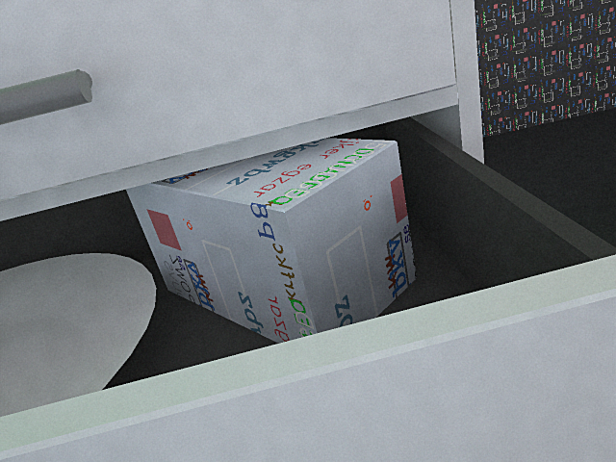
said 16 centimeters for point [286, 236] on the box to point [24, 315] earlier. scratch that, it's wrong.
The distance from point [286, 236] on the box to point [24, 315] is 20 centimeters.
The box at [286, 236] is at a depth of 17 centimeters.
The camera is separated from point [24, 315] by 28 centimeters.
